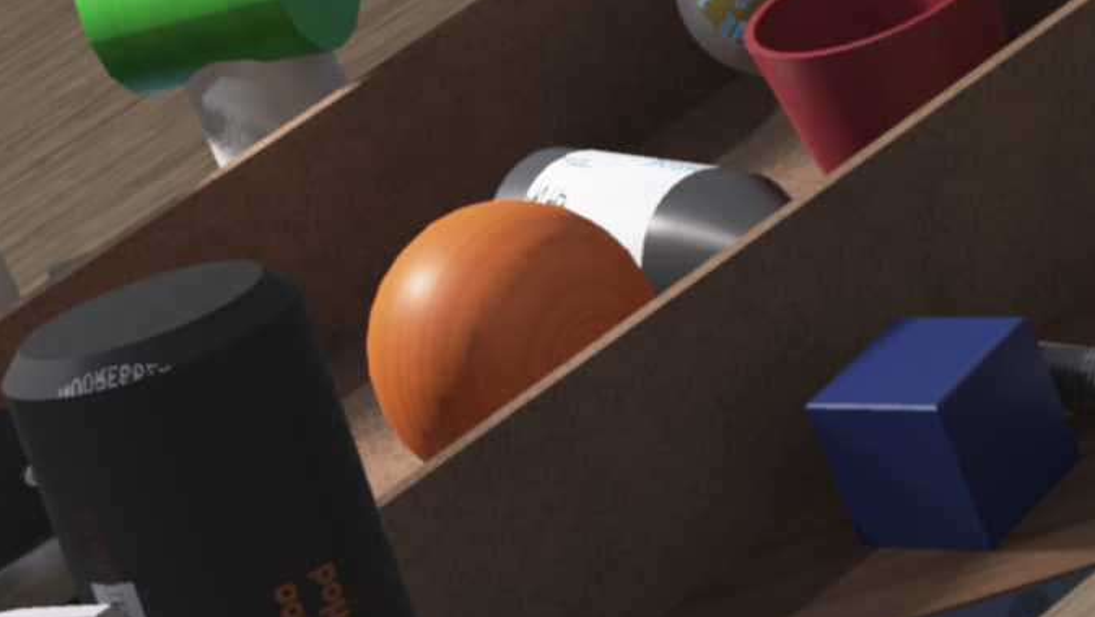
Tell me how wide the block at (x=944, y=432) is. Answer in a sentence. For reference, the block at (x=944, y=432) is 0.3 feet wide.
The block at (x=944, y=432) has a width of 0.3 feet.
